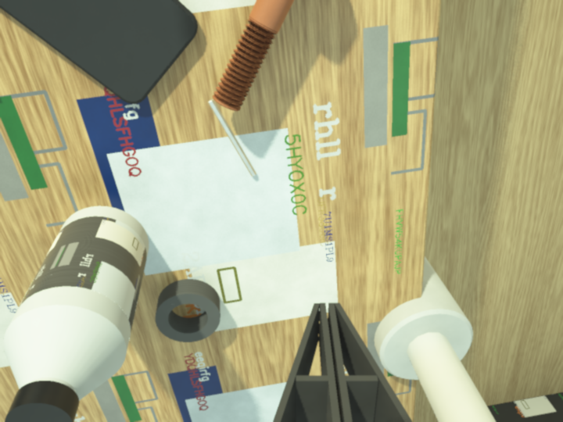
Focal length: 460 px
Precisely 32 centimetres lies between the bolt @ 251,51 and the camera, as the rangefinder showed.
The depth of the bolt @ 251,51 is 32 centimetres.
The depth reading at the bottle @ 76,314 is 28.8 centimetres.
